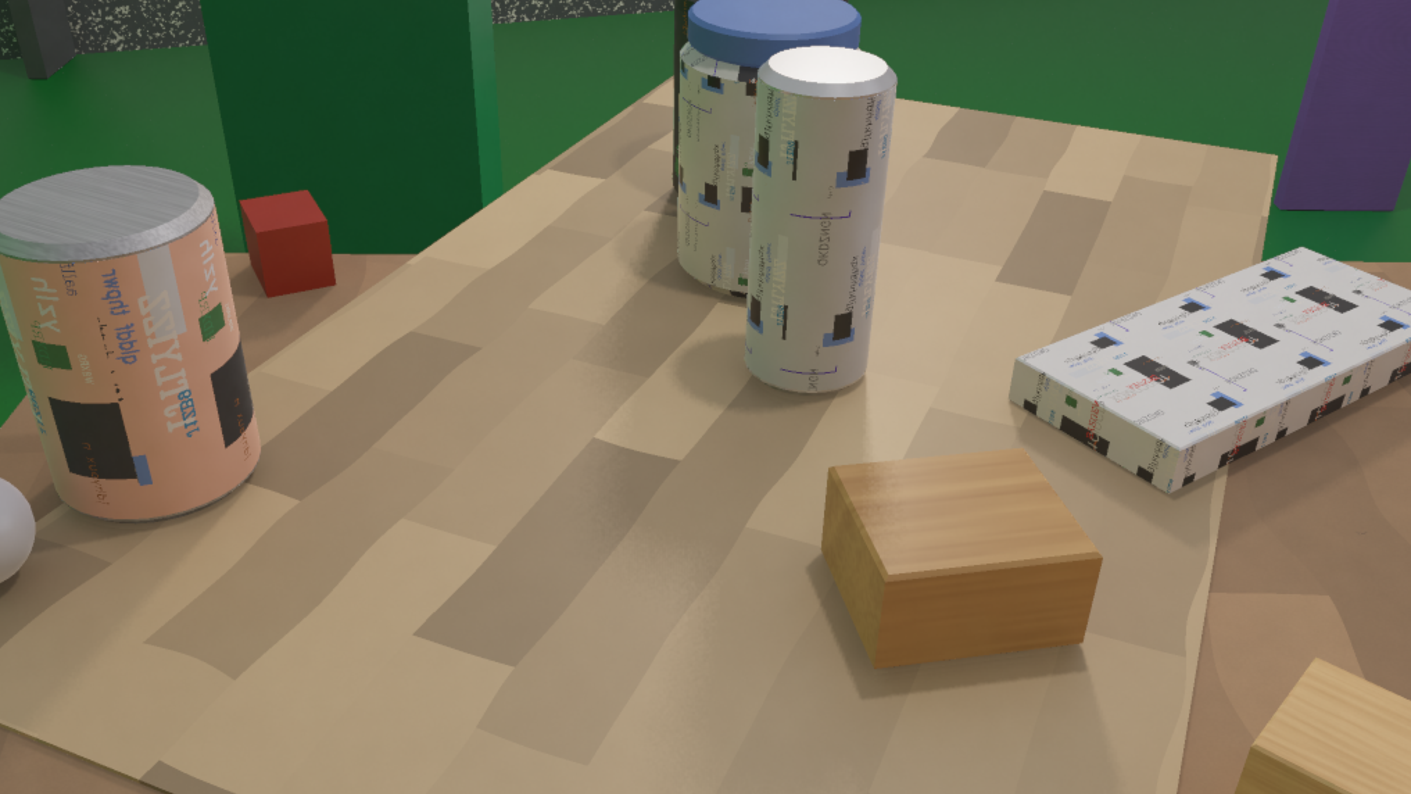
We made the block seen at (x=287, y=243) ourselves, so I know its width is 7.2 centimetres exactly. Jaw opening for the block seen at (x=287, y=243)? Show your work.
Physical size = 7.2 cm (from the question)
Answer: 7.2 cm
